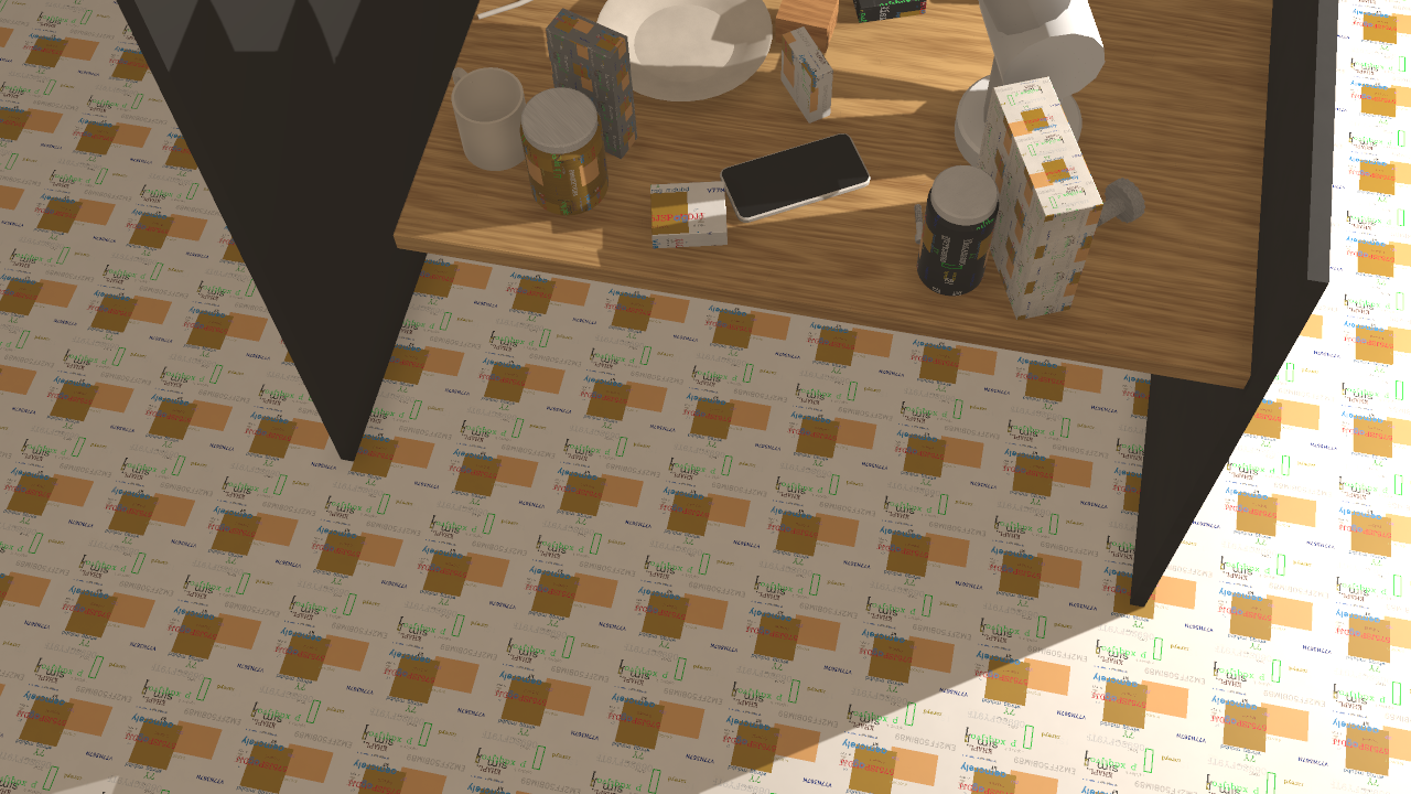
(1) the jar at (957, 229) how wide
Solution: 7 cm
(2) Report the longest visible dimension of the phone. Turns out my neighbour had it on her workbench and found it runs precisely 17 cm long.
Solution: 17 cm
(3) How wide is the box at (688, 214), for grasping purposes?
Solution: 9 cm
